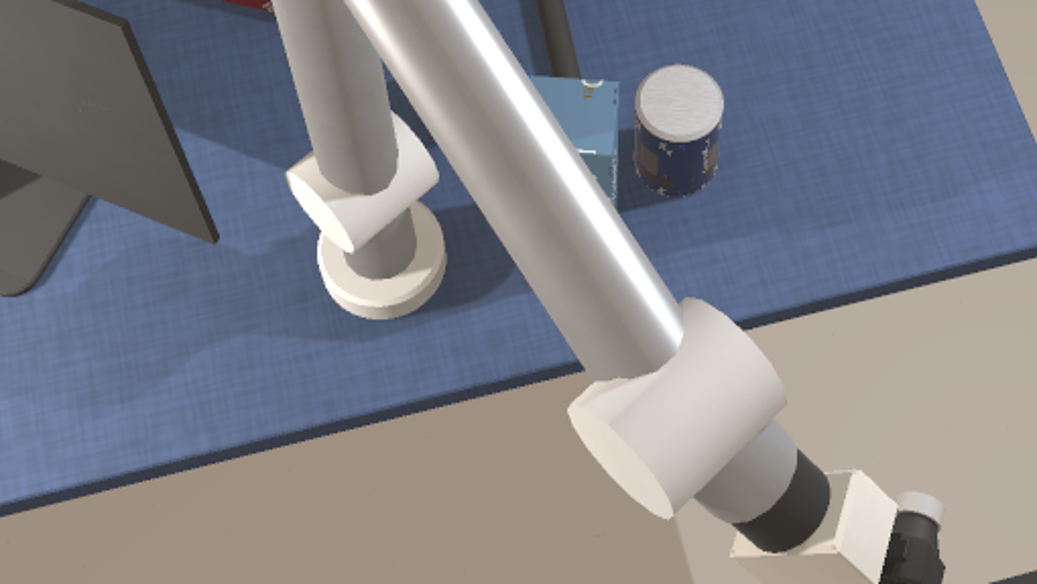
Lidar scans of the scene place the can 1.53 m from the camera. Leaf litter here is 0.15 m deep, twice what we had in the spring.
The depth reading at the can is 1.53 m.
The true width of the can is 0.07 m.
